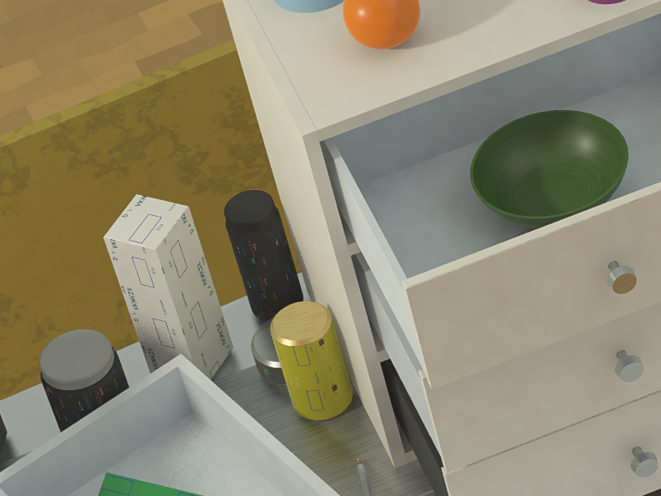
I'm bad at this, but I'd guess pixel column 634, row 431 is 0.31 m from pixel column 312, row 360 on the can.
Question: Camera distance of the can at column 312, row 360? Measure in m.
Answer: 3.38 m

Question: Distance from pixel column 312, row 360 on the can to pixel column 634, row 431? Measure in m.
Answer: 0.38 m

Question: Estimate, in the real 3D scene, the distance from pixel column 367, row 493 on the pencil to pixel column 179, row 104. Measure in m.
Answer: 0.65 m

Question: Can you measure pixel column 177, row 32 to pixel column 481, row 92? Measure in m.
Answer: 2.07 m

